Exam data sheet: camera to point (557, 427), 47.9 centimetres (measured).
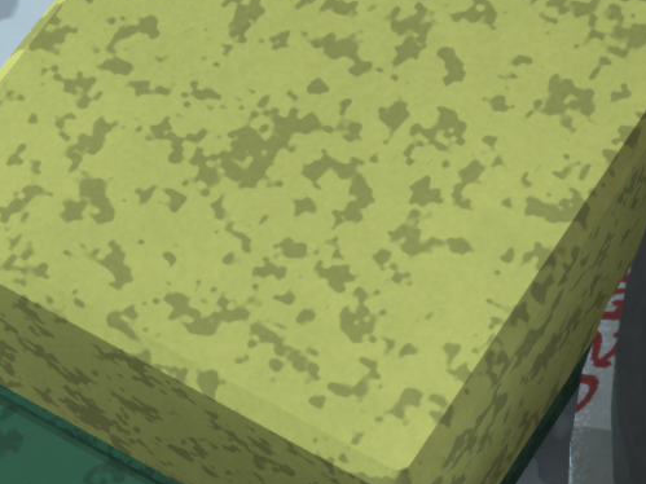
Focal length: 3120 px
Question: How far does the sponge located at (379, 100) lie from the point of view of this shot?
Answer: 45.1 centimetres

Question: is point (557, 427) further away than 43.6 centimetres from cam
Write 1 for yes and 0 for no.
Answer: 1

